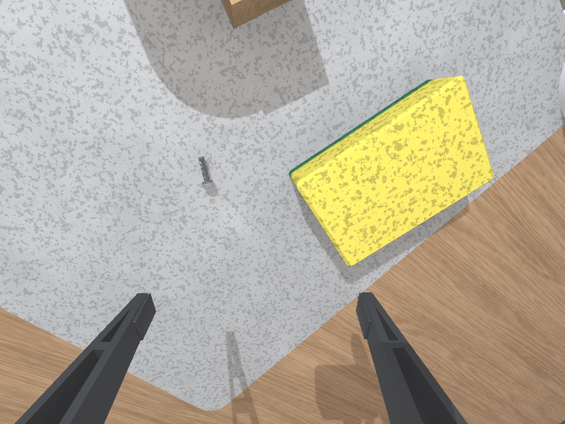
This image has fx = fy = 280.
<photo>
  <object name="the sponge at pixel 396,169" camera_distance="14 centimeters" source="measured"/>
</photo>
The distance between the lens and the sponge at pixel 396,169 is 14 centimeters.
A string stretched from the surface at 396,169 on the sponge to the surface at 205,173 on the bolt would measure 9.8 centimeters.
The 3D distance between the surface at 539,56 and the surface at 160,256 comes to 24.3 centimeters.
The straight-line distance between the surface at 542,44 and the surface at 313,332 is 22.2 centimeters.
